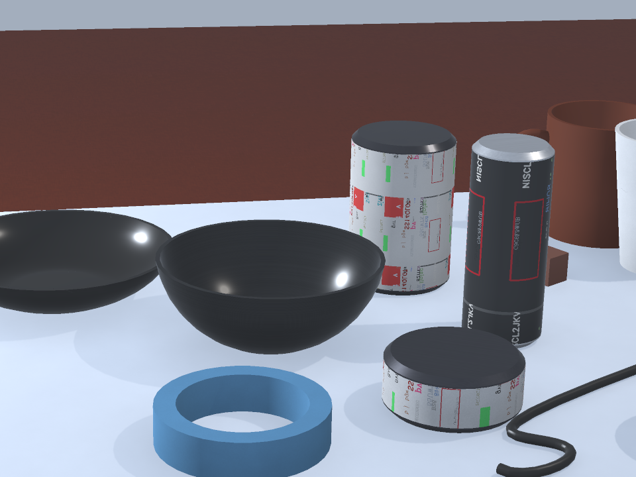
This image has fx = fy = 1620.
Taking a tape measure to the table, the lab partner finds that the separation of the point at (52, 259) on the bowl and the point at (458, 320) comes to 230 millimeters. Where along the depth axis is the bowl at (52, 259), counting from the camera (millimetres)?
~899 millimeters.
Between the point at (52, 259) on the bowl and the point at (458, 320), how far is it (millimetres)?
230 millimeters.
